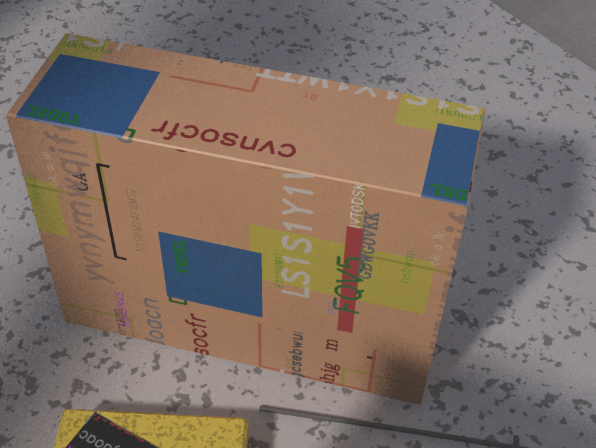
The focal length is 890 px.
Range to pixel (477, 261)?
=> About 58.3 cm from the camera.
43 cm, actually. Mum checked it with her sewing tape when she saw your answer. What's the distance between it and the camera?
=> That's 43 cm.
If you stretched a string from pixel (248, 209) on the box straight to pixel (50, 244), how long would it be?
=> I get 9.5 cm.
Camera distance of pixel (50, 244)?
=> That's 36 cm.
